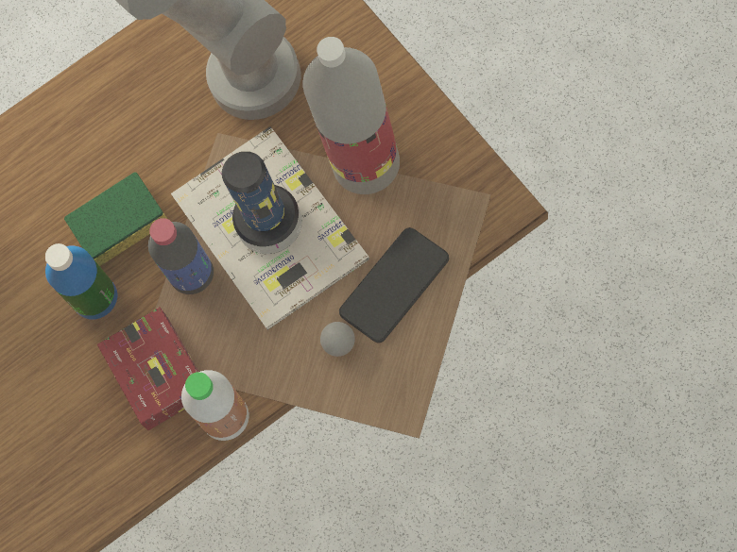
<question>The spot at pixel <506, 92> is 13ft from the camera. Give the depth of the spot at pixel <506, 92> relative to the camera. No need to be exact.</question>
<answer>13ft</answer>
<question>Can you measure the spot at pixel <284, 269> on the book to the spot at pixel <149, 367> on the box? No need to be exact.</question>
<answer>about 1ft</answer>
